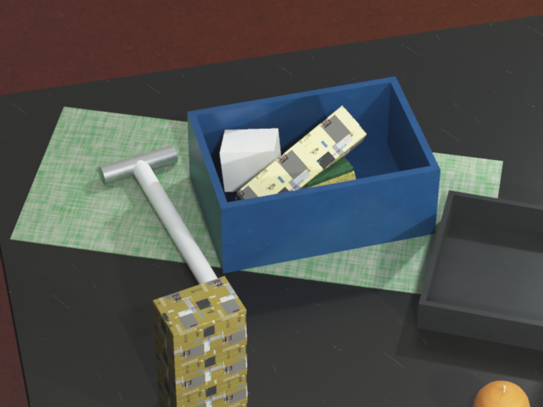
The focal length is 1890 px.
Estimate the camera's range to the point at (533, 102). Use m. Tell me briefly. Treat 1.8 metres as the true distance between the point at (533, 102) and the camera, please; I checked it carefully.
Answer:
1.8 metres.
